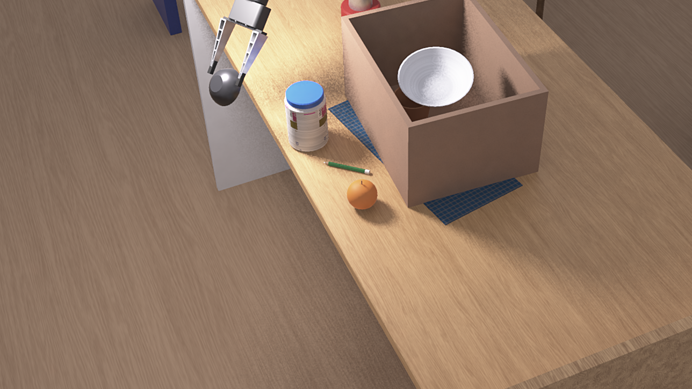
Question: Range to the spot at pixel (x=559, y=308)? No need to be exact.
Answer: 1.9 metres.

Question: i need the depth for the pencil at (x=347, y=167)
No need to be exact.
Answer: 2.2 metres.

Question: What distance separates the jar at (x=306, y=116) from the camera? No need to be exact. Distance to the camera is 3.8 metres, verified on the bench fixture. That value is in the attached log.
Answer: 3.8 metres.

